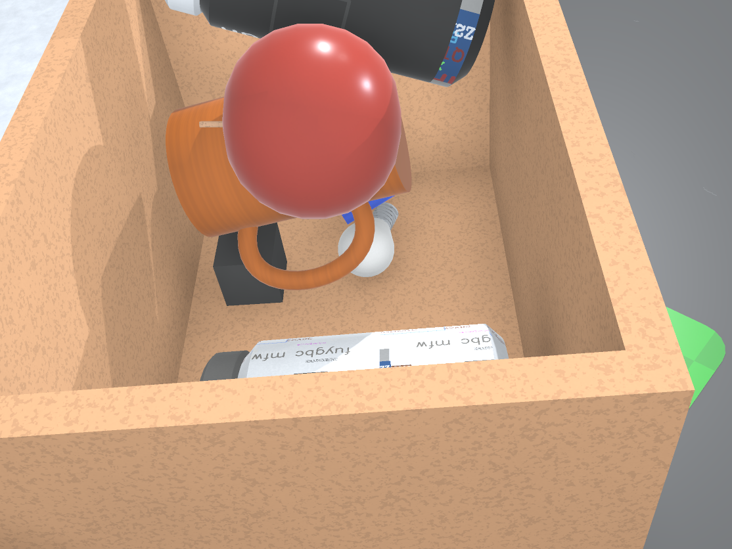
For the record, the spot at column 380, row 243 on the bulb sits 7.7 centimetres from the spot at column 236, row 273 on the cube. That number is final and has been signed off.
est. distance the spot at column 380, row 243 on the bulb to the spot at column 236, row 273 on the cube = 7.7 centimetres
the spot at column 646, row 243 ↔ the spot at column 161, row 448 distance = 32.6 centimetres
